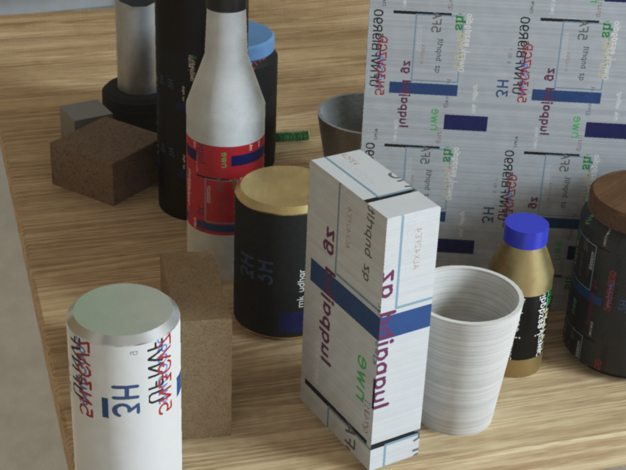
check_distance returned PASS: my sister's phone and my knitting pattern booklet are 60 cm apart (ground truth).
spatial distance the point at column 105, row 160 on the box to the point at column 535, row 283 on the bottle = 41 cm
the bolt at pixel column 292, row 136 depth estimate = 127 cm
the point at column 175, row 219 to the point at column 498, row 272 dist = 33 cm
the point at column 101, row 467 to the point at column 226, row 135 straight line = 30 cm
